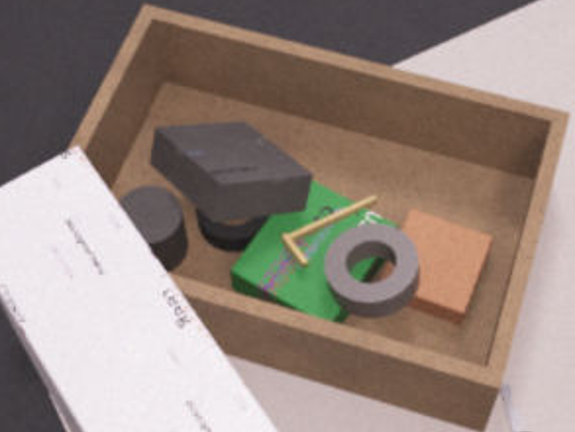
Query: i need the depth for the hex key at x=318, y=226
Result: Roughly 74 centimeters.
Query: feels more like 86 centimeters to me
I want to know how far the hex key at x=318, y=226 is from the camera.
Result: Looks like 74 centimeters.
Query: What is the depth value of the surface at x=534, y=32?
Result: Somewhere near 86 centimeters.
